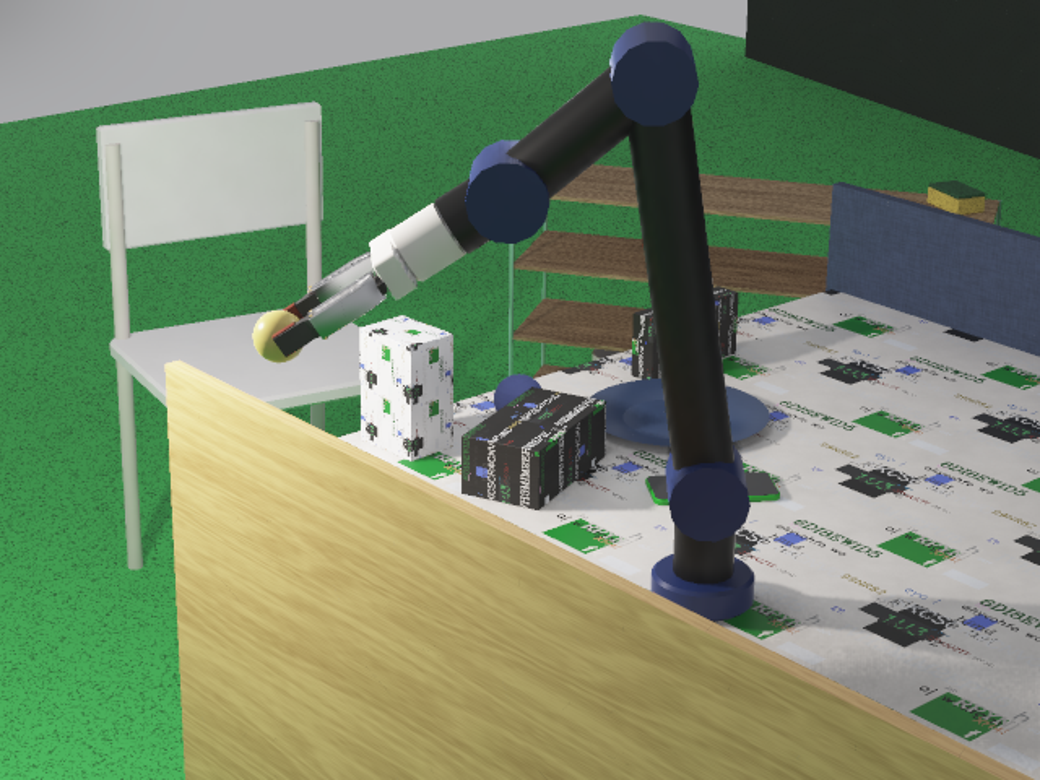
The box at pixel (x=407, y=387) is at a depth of 2.72 m.
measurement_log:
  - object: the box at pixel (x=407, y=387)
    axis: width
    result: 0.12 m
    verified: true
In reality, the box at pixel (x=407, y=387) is 0.12 m wide.
